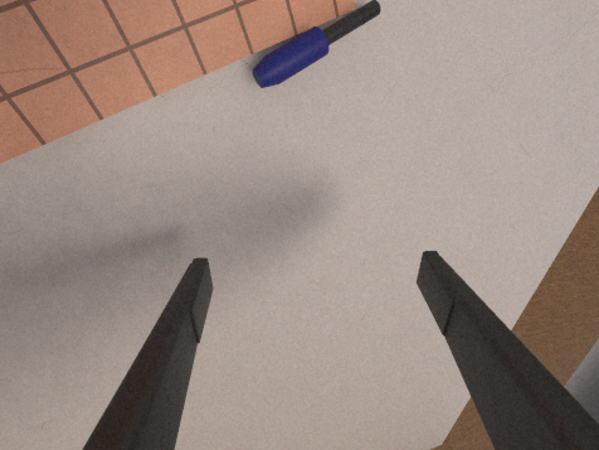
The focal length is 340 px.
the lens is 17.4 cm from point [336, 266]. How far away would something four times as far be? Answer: That would be 69.6 cm.
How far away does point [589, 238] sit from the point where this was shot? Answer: That's 178.8 cm.
